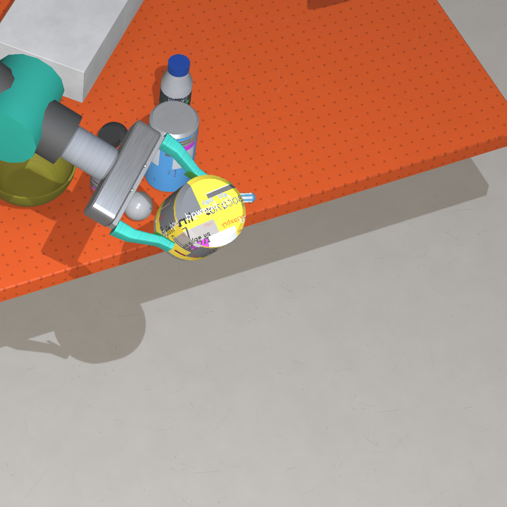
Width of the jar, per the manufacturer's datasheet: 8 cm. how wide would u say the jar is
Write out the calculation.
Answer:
Physical span = 8.0 cm, as given
Answer: 8.0 cm
